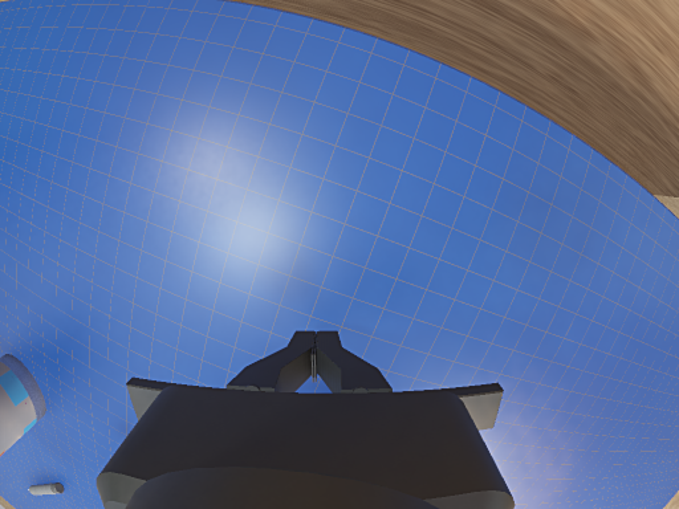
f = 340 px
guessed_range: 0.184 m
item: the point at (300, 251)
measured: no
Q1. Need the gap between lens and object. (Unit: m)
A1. It's roughly 0.167 m from the lens.

